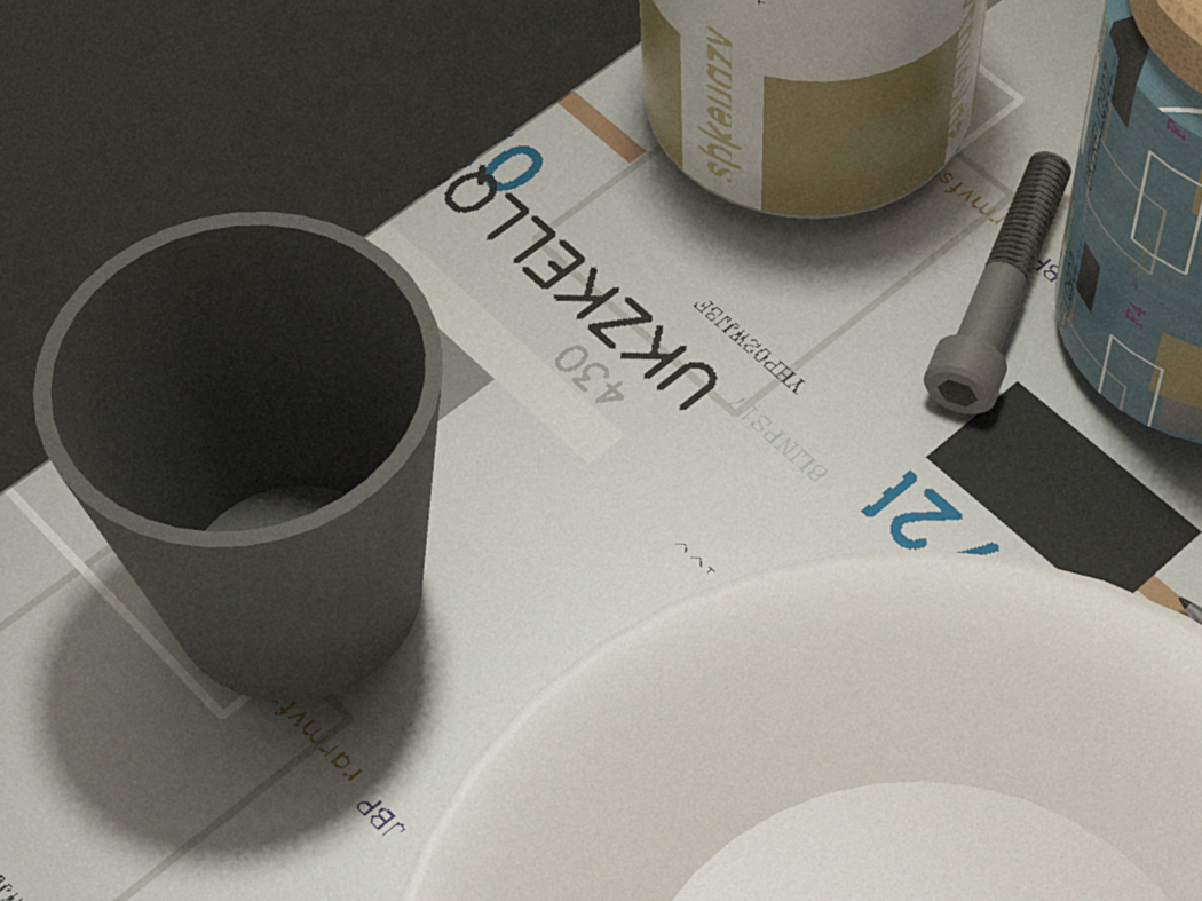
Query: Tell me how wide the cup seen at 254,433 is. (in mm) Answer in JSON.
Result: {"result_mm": 68}
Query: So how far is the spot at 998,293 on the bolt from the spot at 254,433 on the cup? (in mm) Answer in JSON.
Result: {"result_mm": 155}
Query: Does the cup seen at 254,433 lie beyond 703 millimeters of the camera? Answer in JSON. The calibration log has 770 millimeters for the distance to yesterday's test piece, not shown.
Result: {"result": false}
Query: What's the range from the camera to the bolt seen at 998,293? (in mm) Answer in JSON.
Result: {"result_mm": 555}
